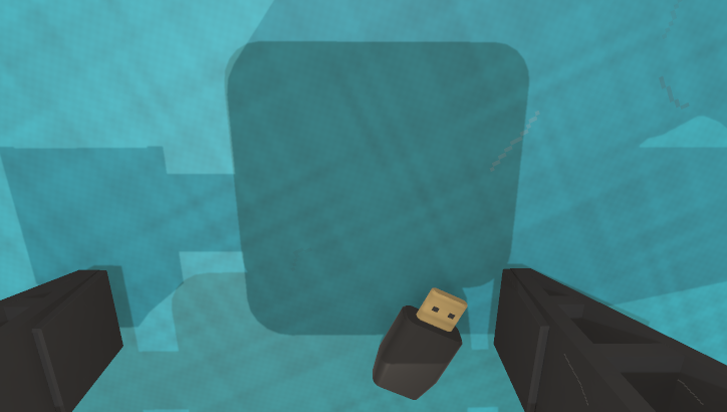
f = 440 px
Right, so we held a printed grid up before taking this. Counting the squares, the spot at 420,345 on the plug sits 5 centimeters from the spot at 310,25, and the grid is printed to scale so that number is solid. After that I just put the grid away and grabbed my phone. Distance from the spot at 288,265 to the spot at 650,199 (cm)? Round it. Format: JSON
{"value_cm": 6}
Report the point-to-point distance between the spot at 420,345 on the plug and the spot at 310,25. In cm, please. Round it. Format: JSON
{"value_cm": 5}
